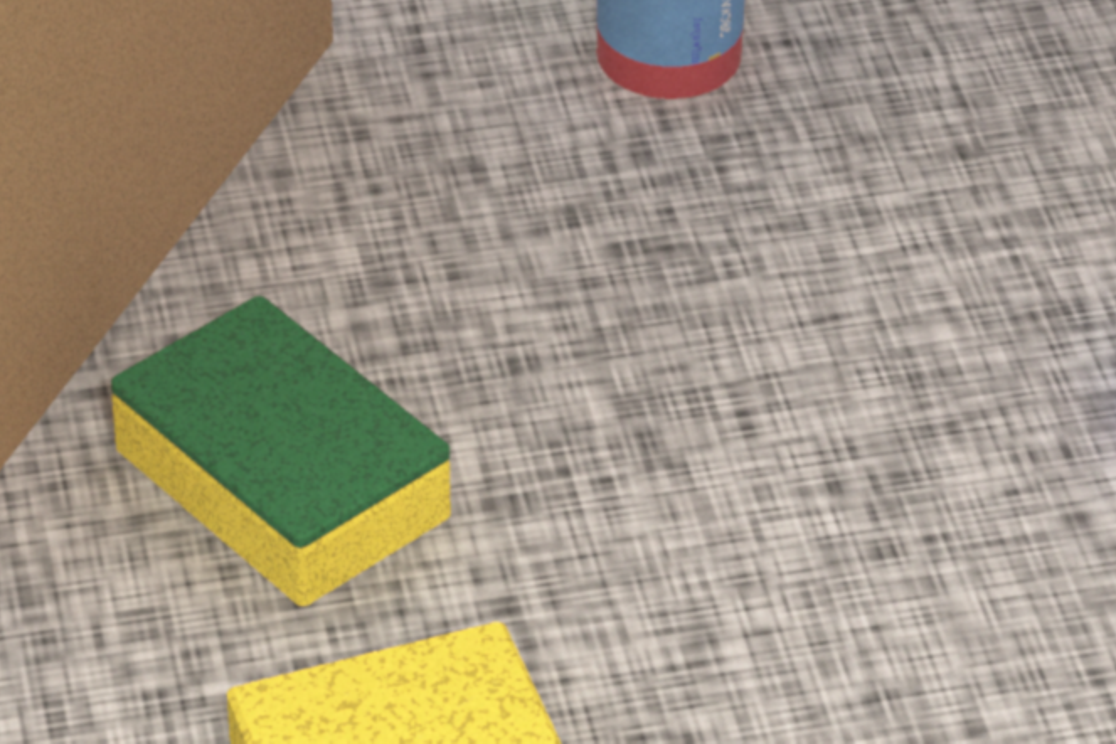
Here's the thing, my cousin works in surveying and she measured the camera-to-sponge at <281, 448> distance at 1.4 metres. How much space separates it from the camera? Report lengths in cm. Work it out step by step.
Depth = 140.0 cm (given)
There's nothing to calculate: the depth is 140.0 cm.
